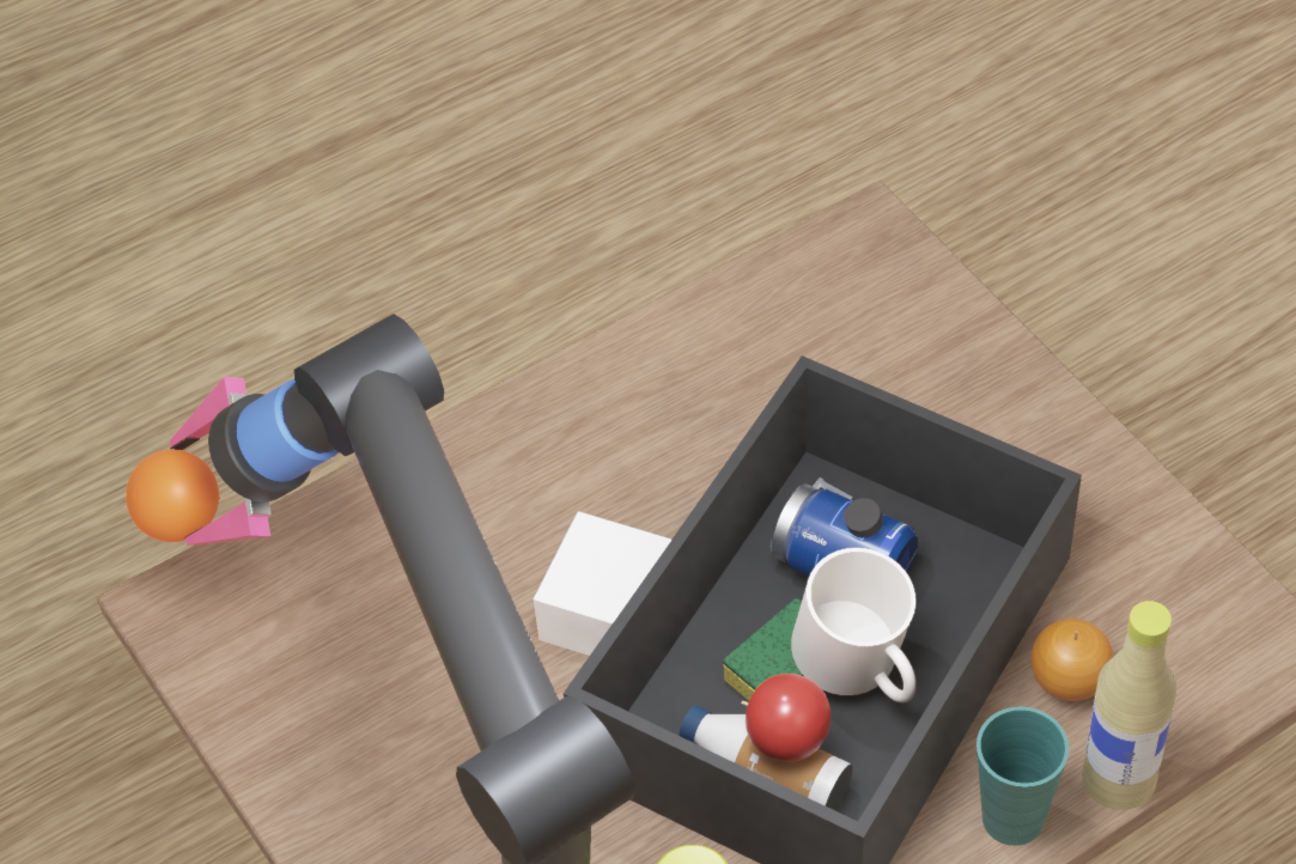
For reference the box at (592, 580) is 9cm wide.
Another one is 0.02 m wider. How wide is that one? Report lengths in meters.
0.11
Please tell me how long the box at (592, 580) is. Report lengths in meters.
0.14
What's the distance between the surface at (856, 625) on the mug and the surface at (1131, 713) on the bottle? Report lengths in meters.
0.34
